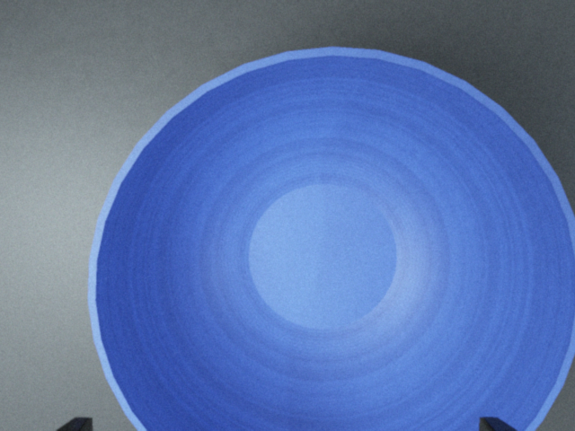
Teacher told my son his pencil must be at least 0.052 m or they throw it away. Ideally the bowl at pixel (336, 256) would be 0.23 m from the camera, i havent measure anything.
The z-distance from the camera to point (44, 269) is 0.305 m.
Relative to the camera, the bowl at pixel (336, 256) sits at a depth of 0.297 m.
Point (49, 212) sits 0.301 m from the camera.
